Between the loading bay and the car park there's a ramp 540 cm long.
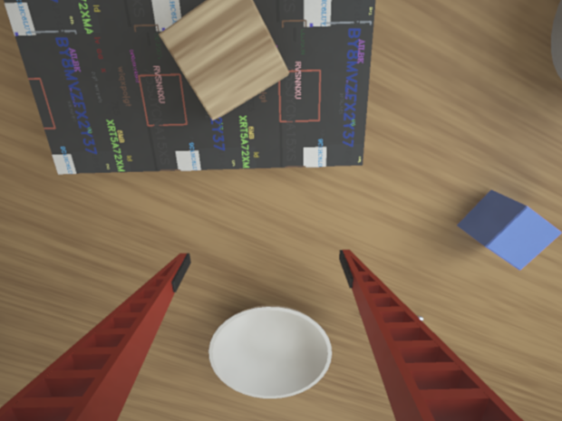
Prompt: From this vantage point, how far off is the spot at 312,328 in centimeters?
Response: 24.7 cm

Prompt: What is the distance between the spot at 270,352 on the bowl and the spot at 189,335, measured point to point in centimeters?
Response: 7.4 cm

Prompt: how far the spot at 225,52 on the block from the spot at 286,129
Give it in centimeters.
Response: 5.7 cm

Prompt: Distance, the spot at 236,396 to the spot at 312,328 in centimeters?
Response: 12.2 cm

